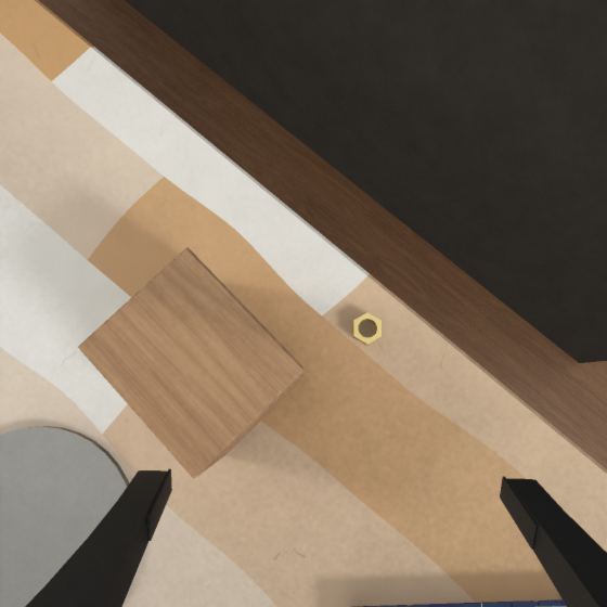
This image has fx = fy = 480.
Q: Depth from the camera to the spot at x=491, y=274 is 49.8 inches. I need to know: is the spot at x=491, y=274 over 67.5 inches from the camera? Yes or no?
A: No
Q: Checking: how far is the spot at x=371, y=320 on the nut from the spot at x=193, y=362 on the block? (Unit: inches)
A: Roughly 4.5 inches
